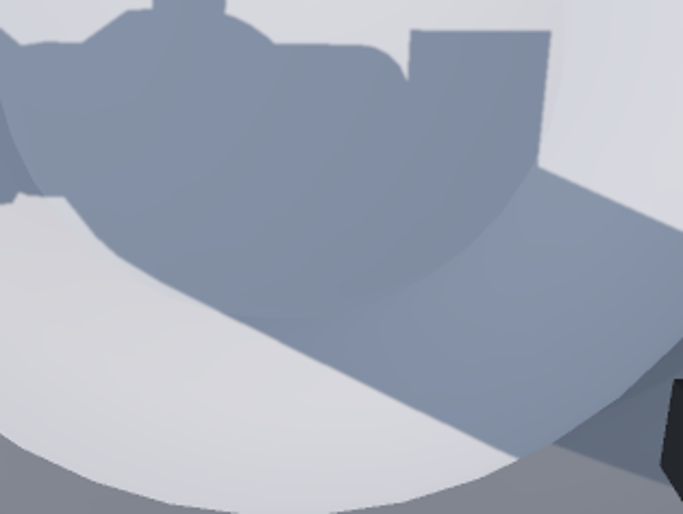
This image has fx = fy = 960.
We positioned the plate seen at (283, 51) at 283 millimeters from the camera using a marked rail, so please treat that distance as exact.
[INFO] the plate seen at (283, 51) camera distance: 283 millimeters
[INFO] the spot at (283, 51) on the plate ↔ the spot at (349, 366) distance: 106 millimeters
